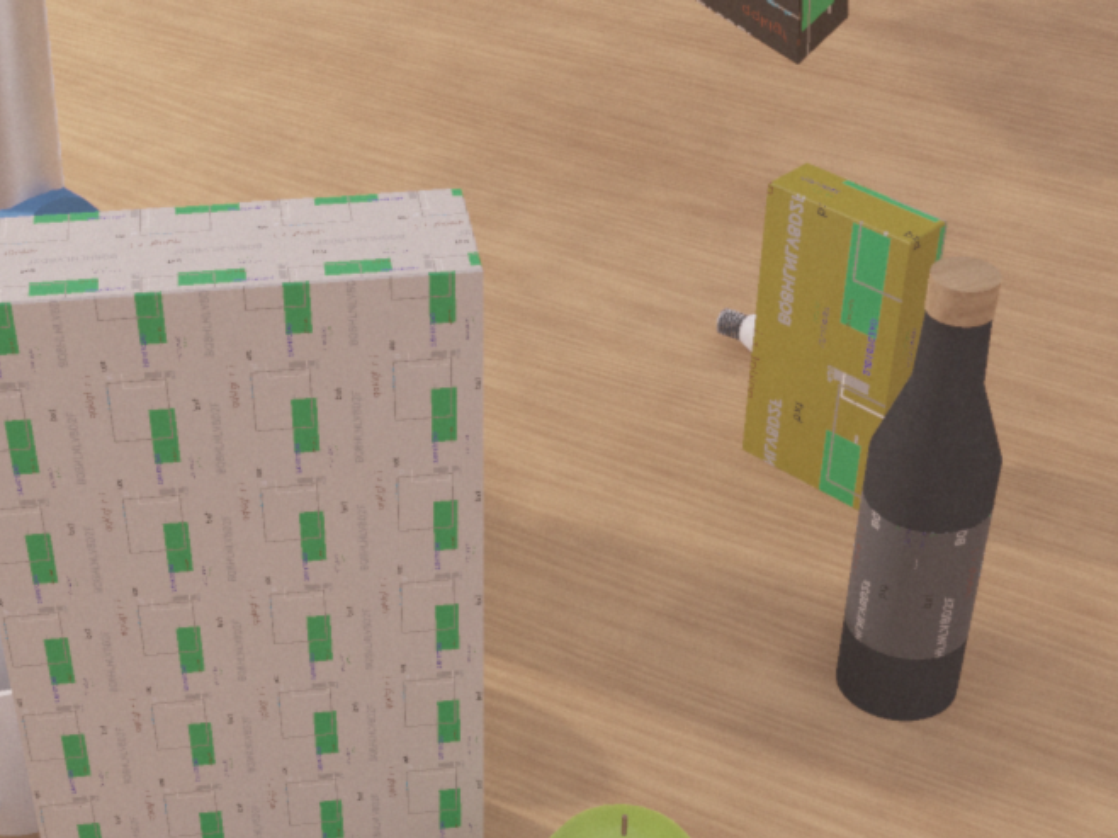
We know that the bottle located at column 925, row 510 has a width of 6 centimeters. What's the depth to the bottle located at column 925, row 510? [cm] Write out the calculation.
True size = 6.0 cm (from the question)
Opposite edges: (863, 478), (994, 498)
Apparent size = sqrt((994 - 863)**2 + (498 - 478)**2) = 133 px
Focal length ~ 2050 px
Distance = focal length * true size / apparent size = 2050 * 6.0 / 133 = 92.5 cm
